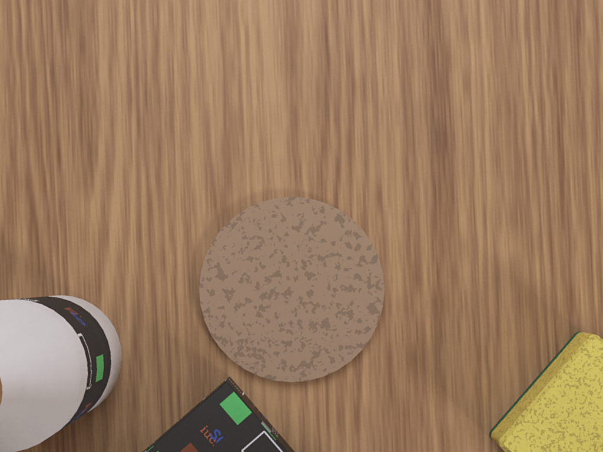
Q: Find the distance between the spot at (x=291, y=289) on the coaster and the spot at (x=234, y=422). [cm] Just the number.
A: 7.2
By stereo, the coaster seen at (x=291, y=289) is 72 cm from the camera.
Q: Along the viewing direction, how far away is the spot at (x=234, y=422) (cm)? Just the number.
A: 69.2
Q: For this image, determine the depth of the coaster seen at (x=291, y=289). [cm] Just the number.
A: 72
